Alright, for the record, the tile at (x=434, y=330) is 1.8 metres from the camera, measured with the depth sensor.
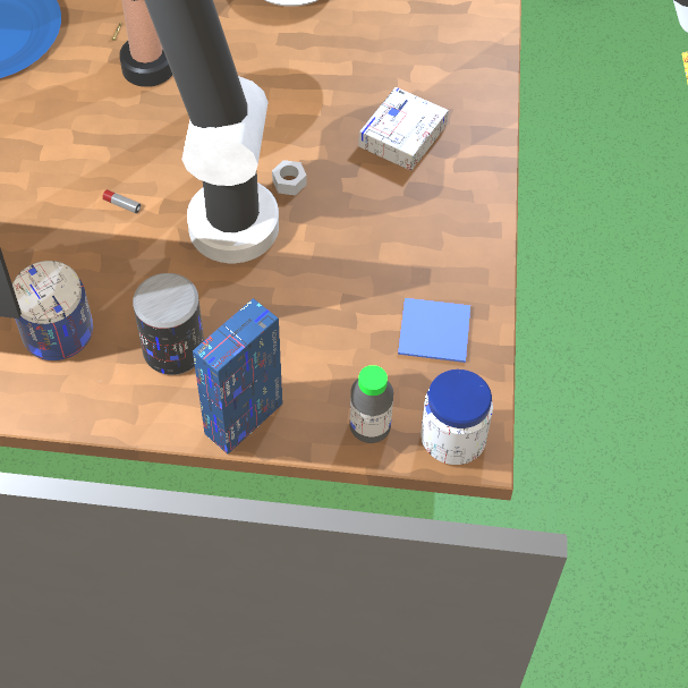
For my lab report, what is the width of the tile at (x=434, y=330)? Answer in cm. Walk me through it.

Depth = 180.0 cm (given)
Opposite edges: (401, 326), (467, 334)
Apparent size = sqrt((467 - 401)**2 + (334 - 326)**2) = 66 px
Focal length ~ 1360 px
Physical size = depth * apparent size / focal length = 180.0 * 66 / 1360 = 8.7 cm
